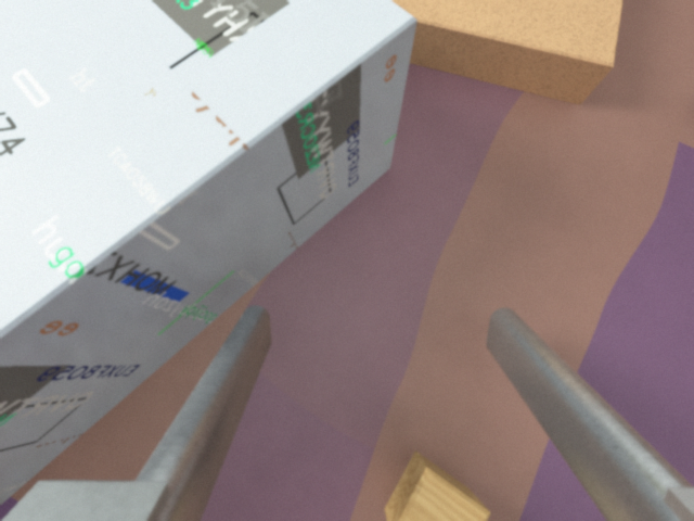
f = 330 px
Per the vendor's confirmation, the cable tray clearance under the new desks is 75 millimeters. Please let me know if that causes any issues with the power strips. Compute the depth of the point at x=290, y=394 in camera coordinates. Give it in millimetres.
117 millimeters
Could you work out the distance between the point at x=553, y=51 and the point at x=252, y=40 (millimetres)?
122 millimeters
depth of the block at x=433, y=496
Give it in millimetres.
90 millimeters
